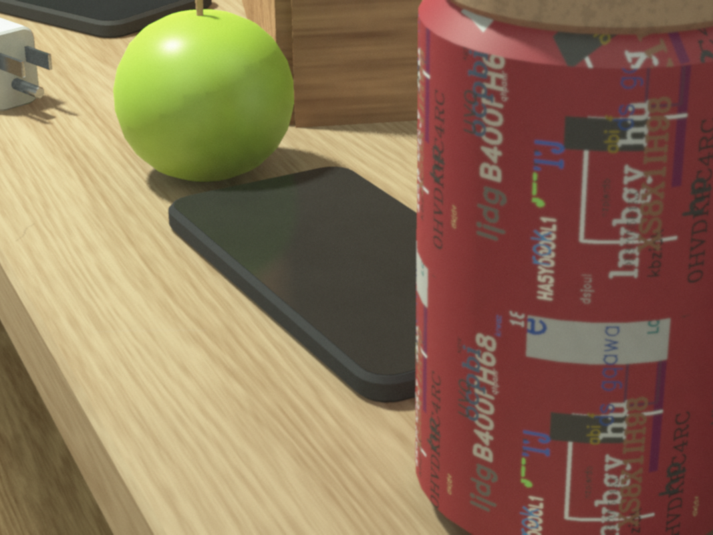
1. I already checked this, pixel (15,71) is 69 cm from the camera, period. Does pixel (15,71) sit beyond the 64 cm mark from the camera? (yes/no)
yes
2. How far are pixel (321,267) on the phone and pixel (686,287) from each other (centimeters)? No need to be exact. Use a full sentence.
From pixel (321,267) on the phone to pixel (686,287) it is 20 cm.
